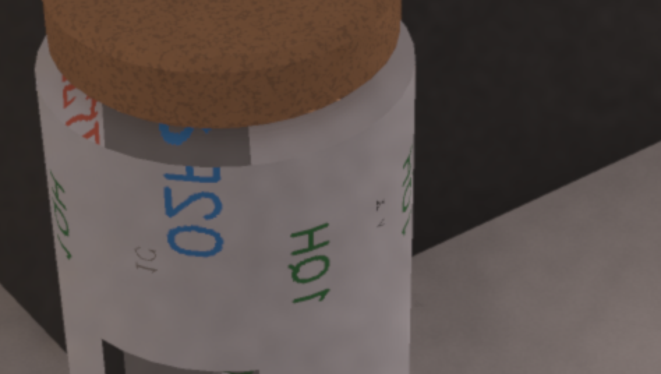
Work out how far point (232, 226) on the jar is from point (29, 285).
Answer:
133 mm.
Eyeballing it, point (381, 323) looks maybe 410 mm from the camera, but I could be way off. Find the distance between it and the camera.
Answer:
405 mm.
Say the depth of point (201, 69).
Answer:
355 mm.
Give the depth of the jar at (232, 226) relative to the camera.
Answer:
372 mm.
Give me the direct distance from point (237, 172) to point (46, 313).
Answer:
139 mm.
